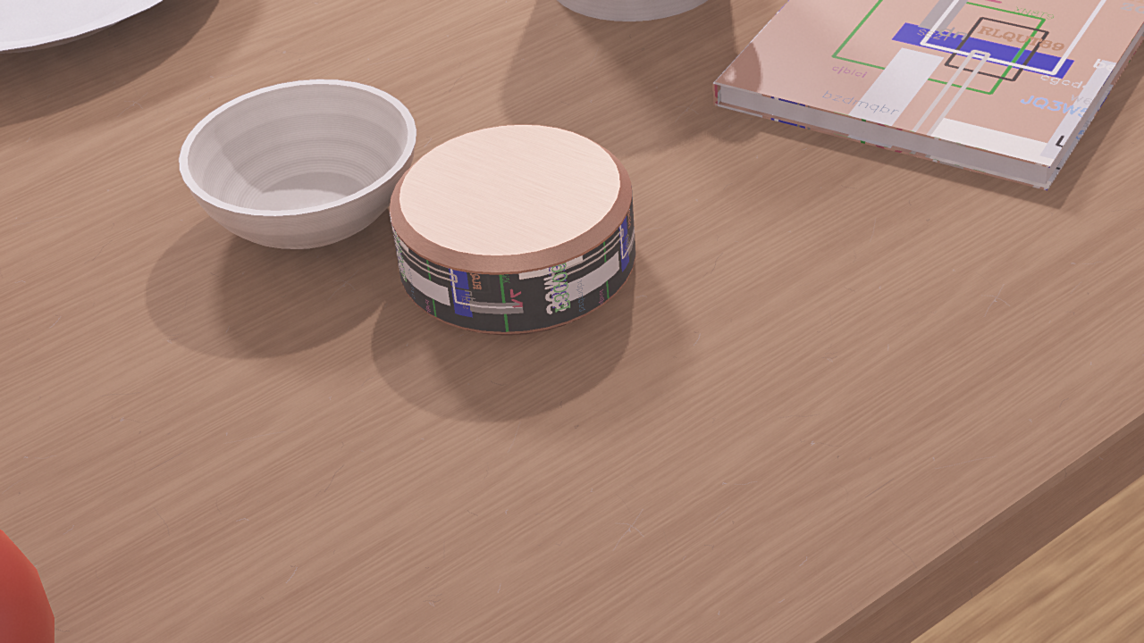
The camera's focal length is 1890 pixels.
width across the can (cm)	8.2
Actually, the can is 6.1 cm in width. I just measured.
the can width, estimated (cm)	6.1
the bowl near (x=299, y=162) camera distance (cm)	53.9
